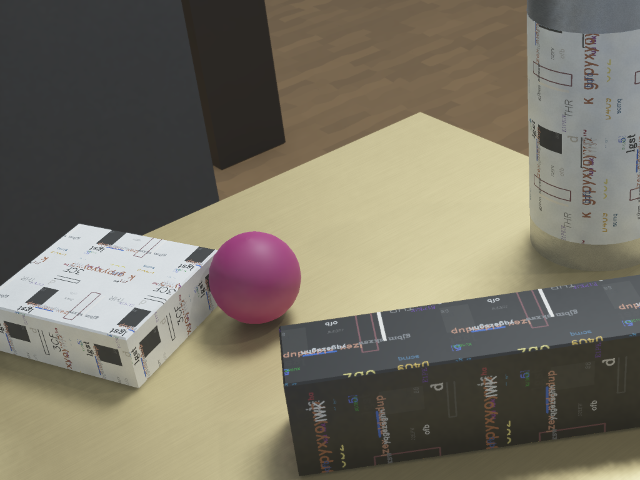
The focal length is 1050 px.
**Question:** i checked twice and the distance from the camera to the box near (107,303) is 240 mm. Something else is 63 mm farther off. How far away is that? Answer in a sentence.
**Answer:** It works out to 303 mm.

